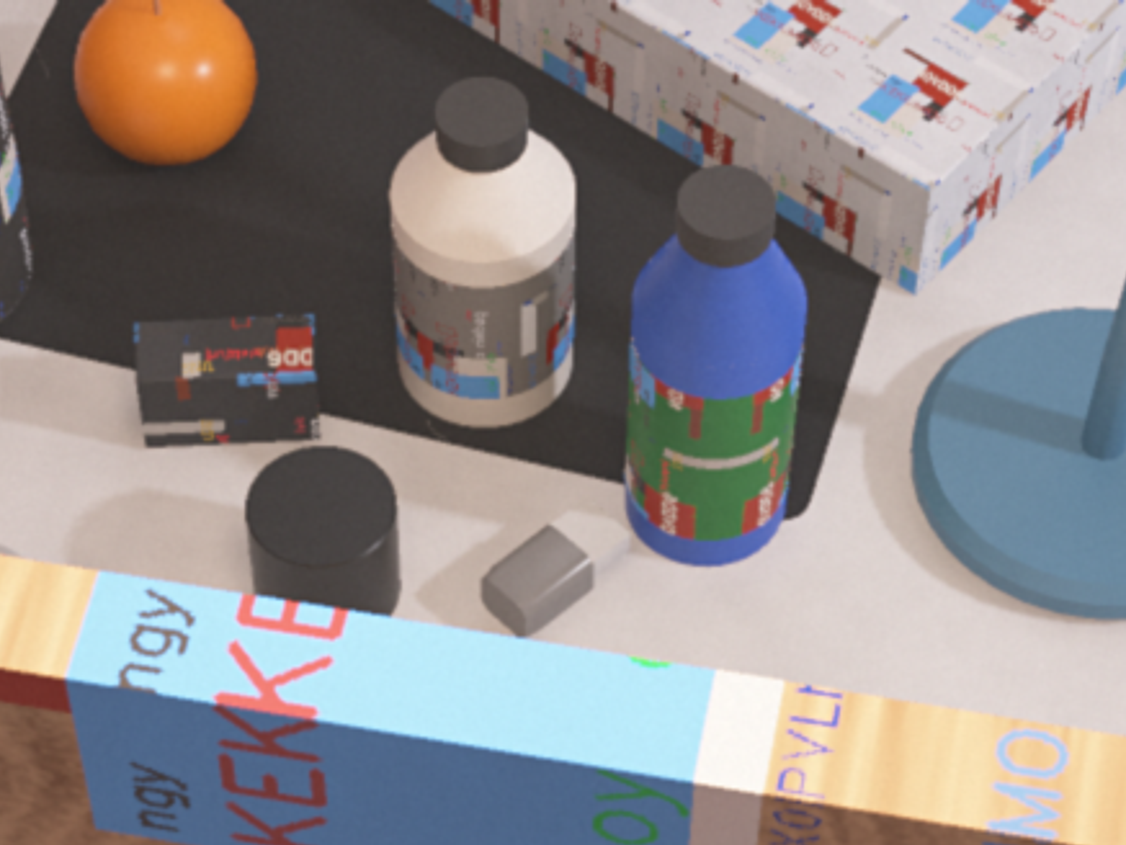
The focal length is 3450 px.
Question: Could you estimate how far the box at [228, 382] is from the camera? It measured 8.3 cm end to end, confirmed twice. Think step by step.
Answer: True span = 8.3 cm (from the question)
Opposite edges: (137, 385), (317, 377)
Span in the image = √((317 - 137)² + (385 - 377)²) = 180 px
Depth = focal length × true span / span in the image = 3450 × 8.3 / 180 = 159.1 cm
